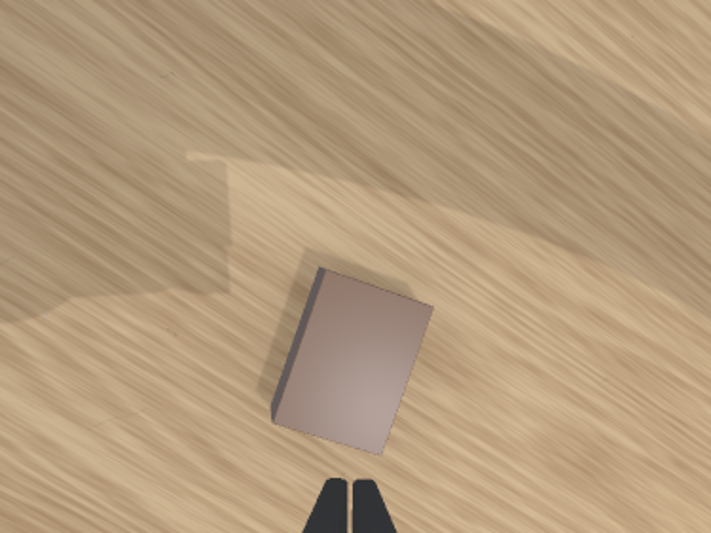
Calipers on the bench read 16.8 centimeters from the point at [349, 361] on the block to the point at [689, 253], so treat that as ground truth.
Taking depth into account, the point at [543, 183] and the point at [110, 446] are 21.3 centimeters apart.
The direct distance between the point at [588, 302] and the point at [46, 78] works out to 24.3 centimeters.
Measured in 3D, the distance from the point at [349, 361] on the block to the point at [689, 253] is 16.8 centimeters.
